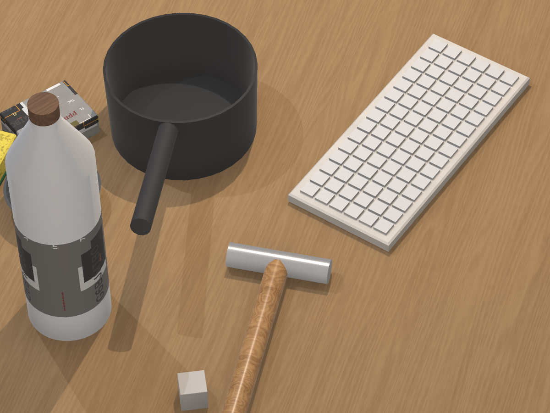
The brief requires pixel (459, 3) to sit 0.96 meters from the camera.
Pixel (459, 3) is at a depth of 2.61 meters.
